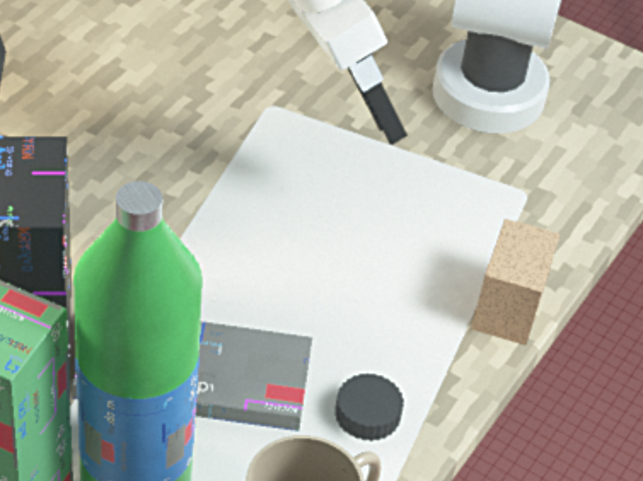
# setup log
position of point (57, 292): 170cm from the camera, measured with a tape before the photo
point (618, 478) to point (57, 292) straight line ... 162.4cm
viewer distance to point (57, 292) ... 170cm
